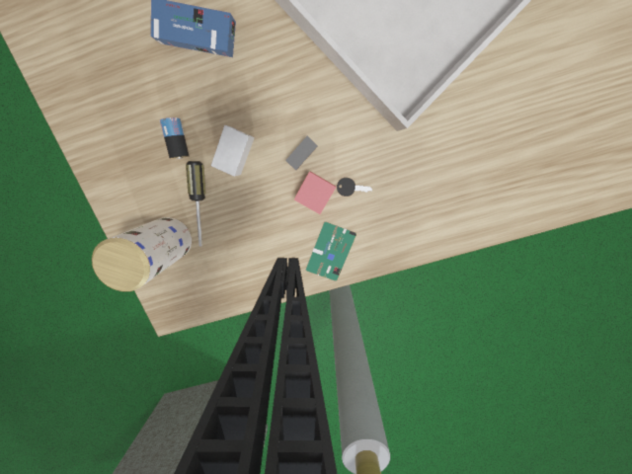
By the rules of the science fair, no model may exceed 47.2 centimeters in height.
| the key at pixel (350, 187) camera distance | 41.7 centimeters |
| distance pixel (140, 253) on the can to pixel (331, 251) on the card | 25.4 centimeters |
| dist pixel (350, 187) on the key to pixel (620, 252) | 165.4 centimeters |
